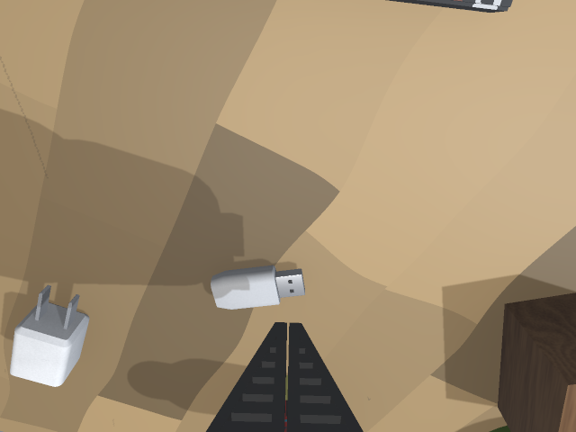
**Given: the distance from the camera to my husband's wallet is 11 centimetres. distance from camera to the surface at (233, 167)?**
Roughly 14 centimetres.

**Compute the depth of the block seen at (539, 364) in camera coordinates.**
Roughly 14.9 centimetres.

